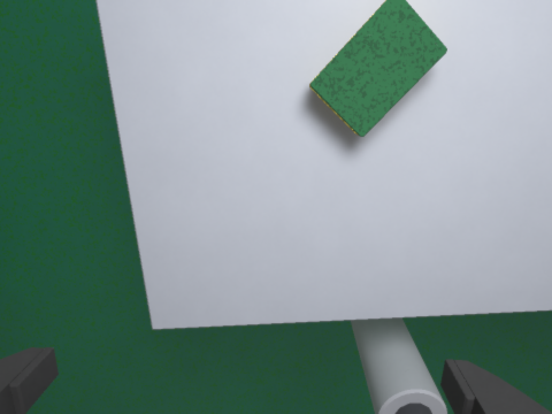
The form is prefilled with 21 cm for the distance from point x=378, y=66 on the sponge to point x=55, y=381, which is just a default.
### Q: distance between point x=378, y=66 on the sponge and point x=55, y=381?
~166.1 cm

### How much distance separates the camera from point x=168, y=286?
~45.4 cm

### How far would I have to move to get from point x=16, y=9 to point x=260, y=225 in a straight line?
~115.2 cm

